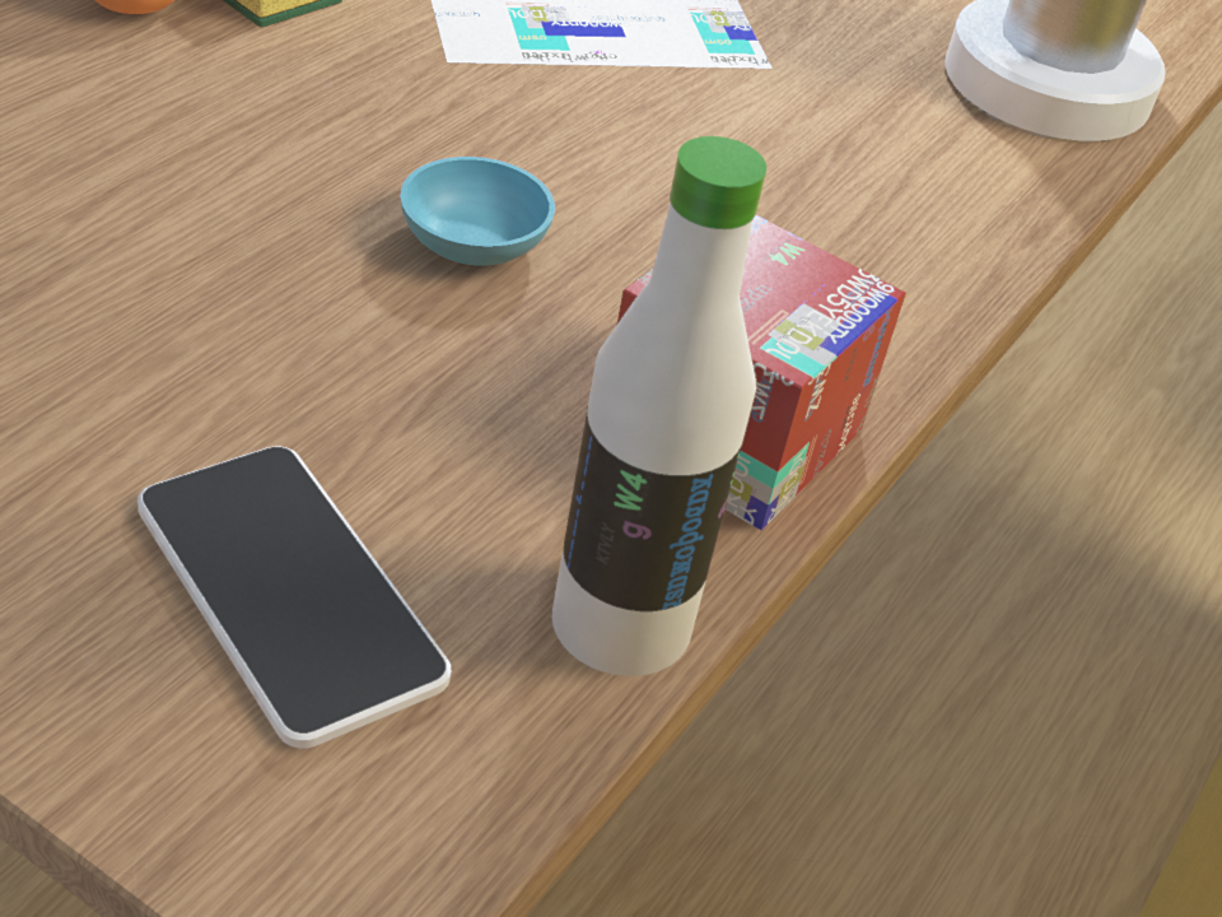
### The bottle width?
Approx. 5.8 centimeters

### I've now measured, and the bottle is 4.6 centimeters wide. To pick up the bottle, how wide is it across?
4.6 centimeters

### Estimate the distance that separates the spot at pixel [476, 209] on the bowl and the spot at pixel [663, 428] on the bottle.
Approx. 27.5 centimeters

